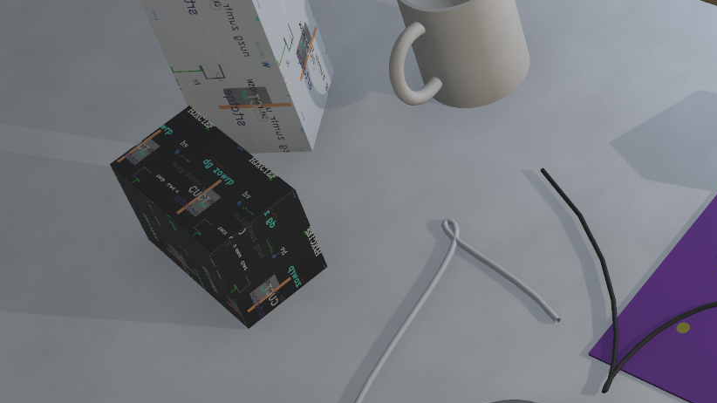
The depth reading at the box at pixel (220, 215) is 1.22 m.
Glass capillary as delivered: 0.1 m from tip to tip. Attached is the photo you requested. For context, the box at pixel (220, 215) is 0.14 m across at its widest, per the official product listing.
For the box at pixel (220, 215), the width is 0.14 m.
